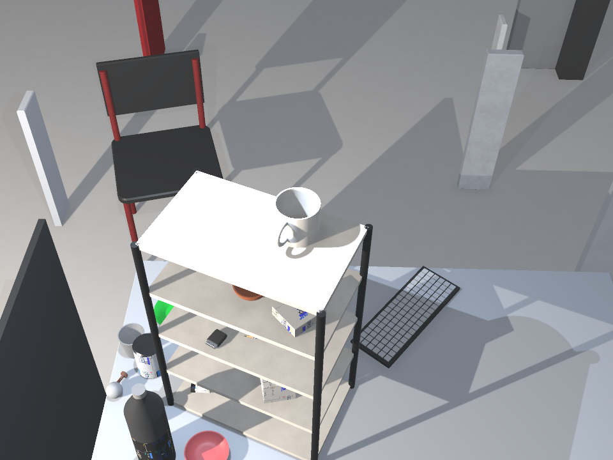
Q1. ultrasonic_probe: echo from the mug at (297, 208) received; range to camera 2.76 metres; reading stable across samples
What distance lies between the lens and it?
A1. The camera is 2.76 metres from the mug at (297, 208).

